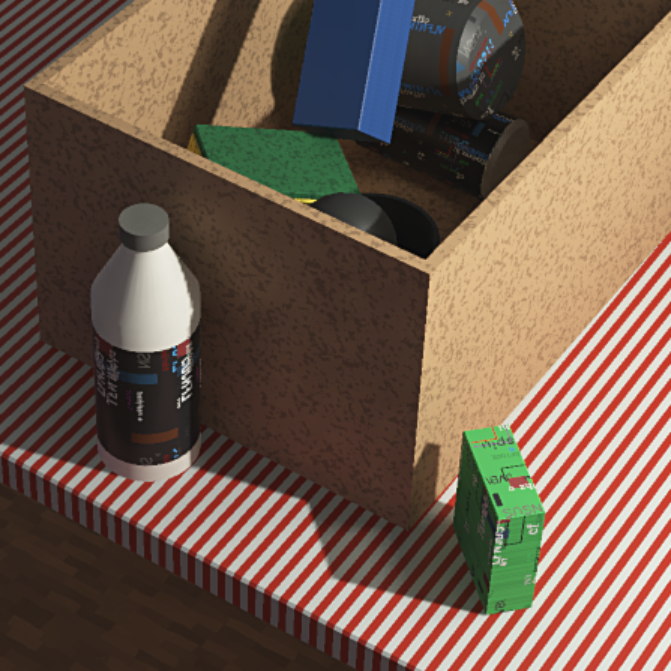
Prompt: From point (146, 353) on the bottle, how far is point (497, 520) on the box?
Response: Roughly 0.24 m.

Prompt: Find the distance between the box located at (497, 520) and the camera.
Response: Roughly 1.37 m.

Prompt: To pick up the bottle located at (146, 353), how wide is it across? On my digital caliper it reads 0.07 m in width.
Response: 0.07 m.

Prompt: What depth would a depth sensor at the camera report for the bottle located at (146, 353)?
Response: Roughly 1.53 m.

